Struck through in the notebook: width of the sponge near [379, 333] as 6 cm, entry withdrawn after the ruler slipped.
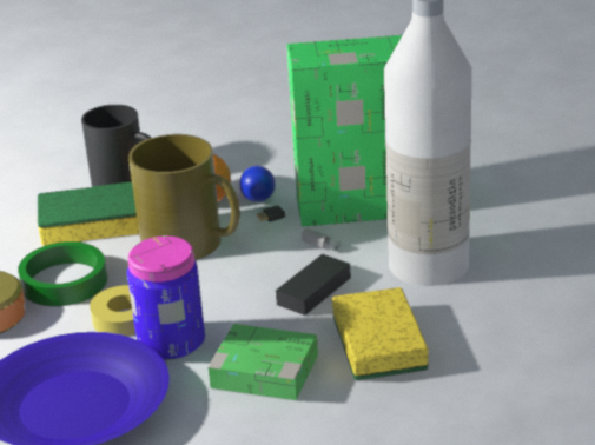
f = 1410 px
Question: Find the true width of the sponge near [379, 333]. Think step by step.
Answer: Depth ≈ 139.8 cm
Opposite edges: (340, 339), (418, 327)
Span in the image = √((418 − 340)² + (339 − 327)²) = 79 px
Actual span = depth × span in the image / focal length = 139.8 × 79 / 1410 = 7.8 cm
